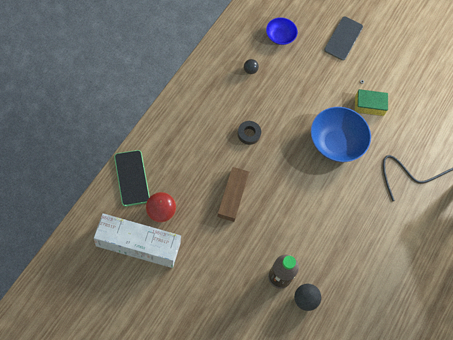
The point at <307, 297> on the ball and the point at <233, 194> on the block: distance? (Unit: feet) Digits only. 1.1
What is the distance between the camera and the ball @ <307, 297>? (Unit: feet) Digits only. 5.5
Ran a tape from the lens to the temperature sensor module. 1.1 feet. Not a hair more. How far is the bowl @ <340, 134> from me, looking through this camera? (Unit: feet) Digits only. 6.3
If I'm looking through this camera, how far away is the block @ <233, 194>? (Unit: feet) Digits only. 5.9
